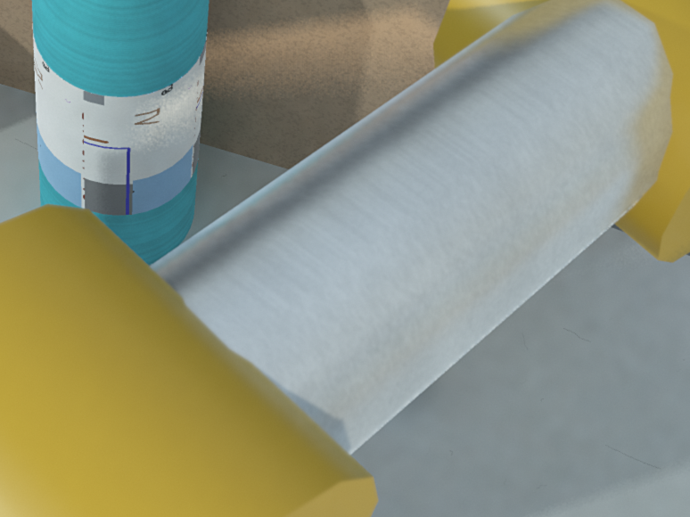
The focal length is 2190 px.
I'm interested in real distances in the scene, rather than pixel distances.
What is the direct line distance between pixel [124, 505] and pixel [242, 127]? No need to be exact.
51 centimetres
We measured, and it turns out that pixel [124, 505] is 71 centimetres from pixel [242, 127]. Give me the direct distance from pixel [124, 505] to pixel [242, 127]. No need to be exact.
71 centimetres
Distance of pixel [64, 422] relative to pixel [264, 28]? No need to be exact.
63 centimetres
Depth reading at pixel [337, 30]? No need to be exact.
109 centimetres
